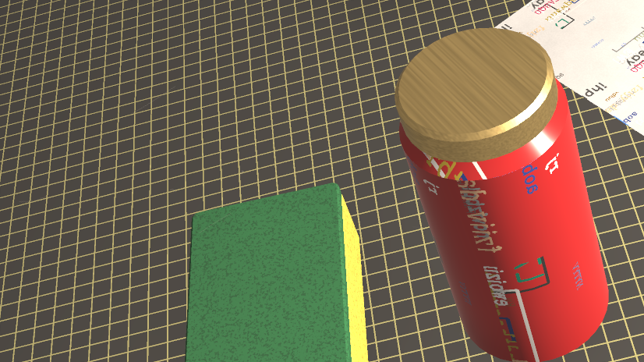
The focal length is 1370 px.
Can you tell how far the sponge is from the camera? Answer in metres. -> Approx. 0.582 metres.
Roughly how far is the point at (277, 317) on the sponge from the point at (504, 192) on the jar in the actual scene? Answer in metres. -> Approx. 0.133 metres.
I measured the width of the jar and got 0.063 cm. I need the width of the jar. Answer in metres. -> I think there's been a mix-up: it looks like 0.063 metres, not 0.063 cm.
